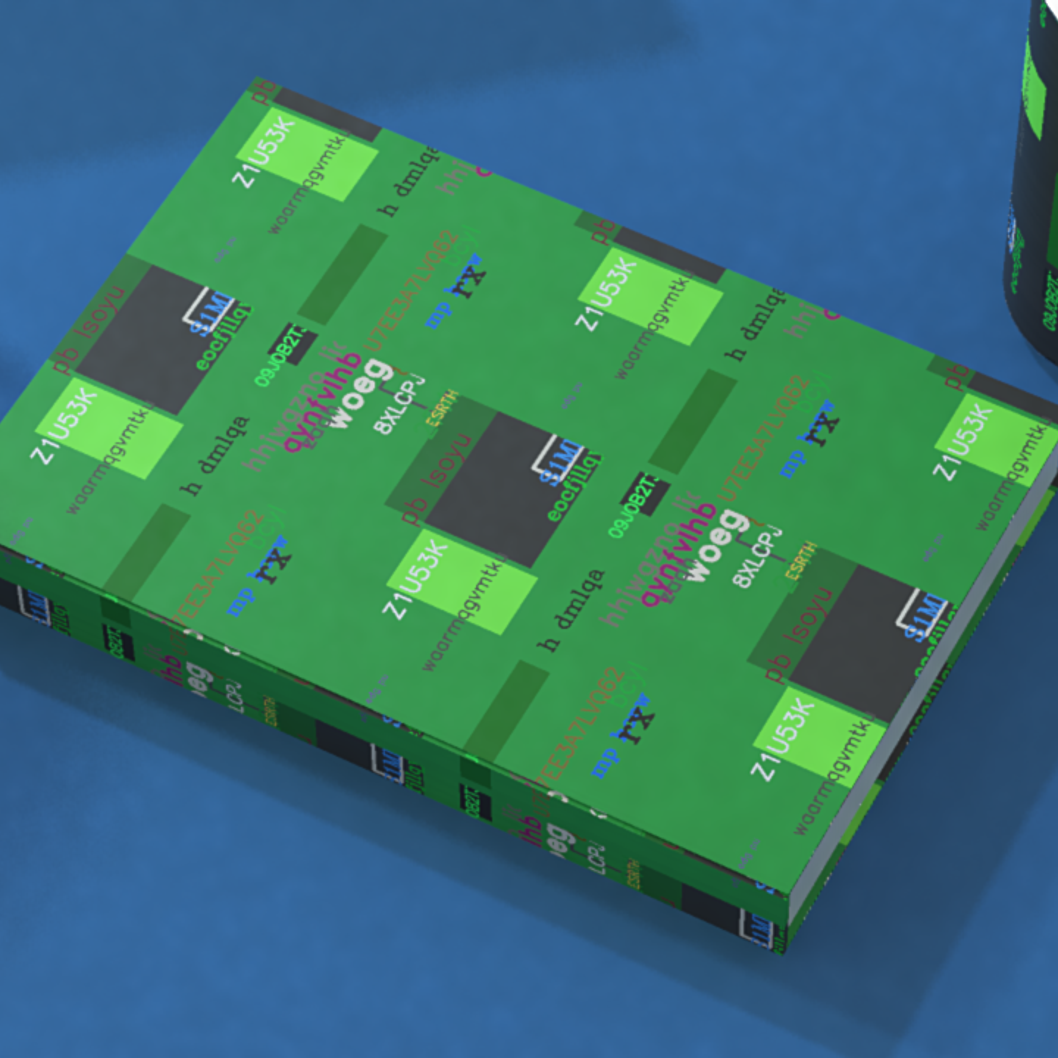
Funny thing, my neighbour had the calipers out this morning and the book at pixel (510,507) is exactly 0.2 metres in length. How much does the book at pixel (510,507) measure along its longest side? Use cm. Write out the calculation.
Physical size: about 20.0 cm (from the question)
So the length is 20.0 cm.
